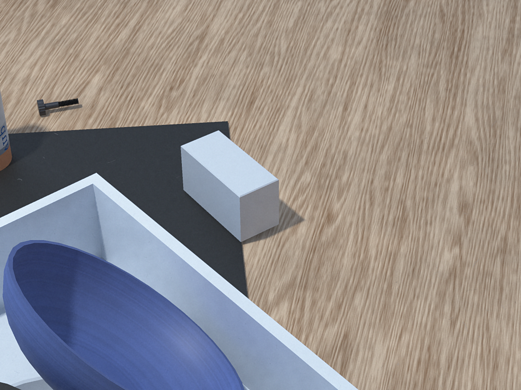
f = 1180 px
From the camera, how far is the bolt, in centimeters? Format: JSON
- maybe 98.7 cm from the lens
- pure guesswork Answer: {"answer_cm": 107.5}
